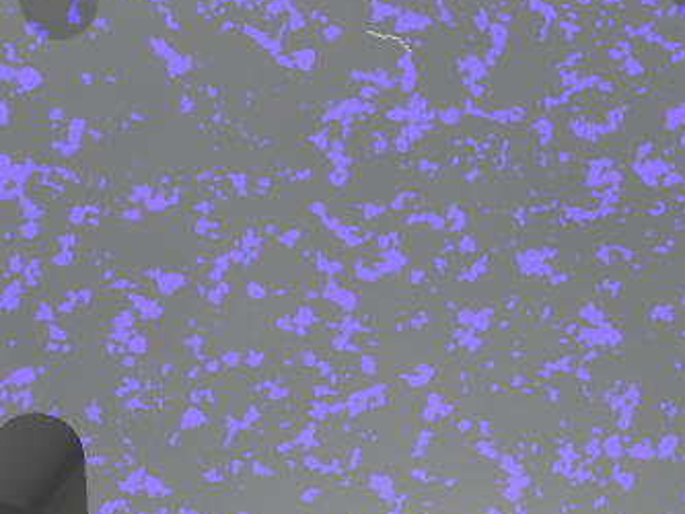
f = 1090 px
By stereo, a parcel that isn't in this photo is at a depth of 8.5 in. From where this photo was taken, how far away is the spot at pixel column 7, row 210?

The z-distance from the camera to the spot at pixel column 7, row 210 is 7 in.

